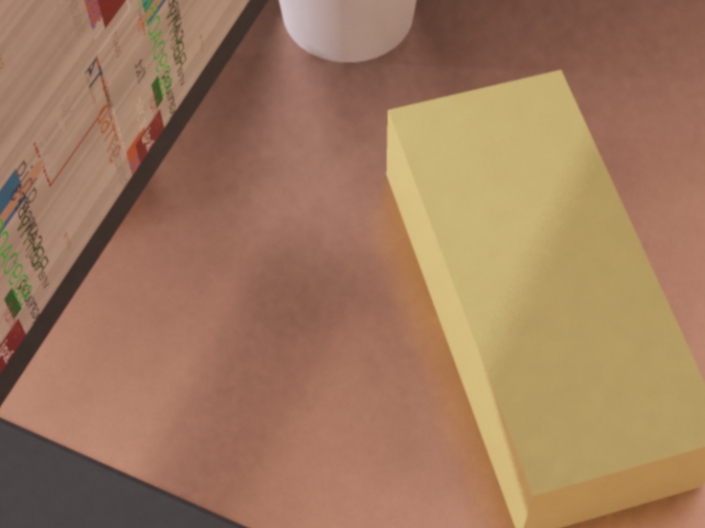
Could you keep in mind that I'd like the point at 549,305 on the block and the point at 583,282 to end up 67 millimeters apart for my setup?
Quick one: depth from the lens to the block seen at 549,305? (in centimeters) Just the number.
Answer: 38.9
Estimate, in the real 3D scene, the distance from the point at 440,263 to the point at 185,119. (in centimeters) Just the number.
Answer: 9.5
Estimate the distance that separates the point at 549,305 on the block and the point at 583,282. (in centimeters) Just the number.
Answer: 1.3
